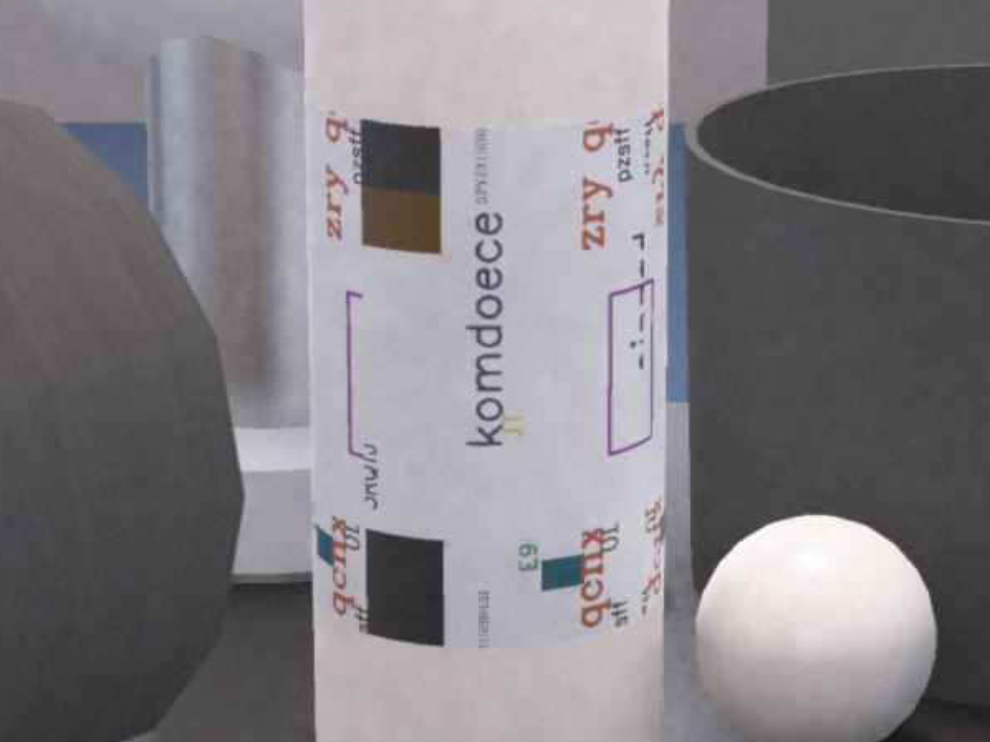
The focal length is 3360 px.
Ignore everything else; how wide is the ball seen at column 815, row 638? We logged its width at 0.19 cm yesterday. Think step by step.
0.19 cm can't be right, so I'll go by the picture.
Distance from the camera ≈ 73.2 cm
Opposite edges: (730, 722), (900, 552)
Apparent size = √((900 - 730)² + (722 - 552)²) = 240 px
Physical size = distance from the camera · apparent size / focal length = 73.2 · 240 / 3360 = 5.2 cm
